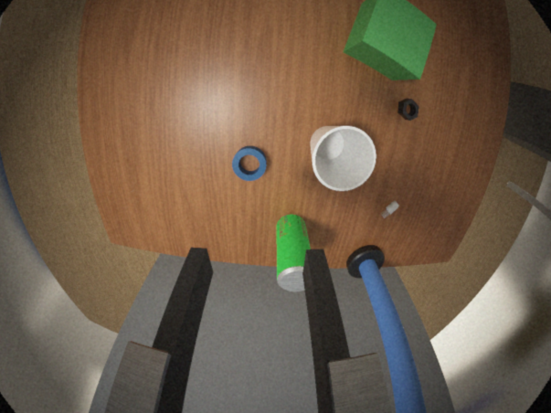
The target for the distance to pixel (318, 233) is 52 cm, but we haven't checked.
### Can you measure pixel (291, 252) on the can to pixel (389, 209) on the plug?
Around 21.7 cm.

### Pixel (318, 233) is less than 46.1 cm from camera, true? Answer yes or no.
Yes.

